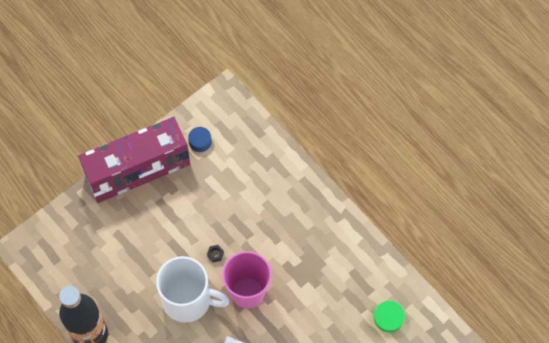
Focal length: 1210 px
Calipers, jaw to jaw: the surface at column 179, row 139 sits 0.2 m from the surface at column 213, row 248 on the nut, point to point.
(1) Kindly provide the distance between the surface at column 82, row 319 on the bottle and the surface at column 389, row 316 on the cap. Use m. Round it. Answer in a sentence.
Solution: It comes to 0.5 m.
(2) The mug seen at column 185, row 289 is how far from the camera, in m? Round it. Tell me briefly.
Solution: 2.1 m.
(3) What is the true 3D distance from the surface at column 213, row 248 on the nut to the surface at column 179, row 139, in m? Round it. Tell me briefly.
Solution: Straight line: 0.2 m.
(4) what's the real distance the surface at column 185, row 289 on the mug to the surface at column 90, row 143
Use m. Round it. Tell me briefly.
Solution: 0.9 m
